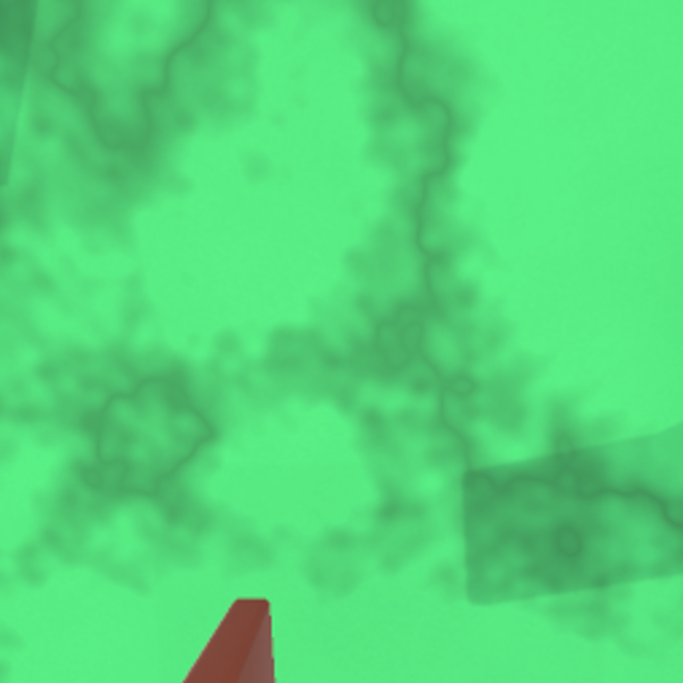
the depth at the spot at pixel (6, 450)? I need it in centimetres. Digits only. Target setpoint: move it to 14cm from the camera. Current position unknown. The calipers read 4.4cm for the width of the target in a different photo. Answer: 14.5
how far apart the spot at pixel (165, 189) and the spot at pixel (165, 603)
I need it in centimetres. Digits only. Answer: 6.1
